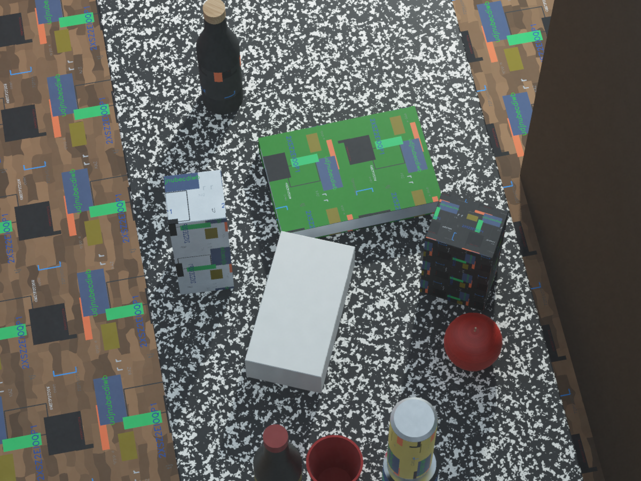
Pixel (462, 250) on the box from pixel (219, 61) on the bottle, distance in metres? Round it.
approx. 0.4 metres

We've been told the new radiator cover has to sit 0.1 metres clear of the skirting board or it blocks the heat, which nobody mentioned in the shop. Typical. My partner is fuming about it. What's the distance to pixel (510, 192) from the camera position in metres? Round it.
approx. 3.6 metres

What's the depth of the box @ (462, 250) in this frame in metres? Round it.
approx. 2.4 metres

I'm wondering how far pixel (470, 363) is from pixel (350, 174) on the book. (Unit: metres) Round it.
approx. 0.3 metres

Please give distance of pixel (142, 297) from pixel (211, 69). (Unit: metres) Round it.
approx. 1 metre

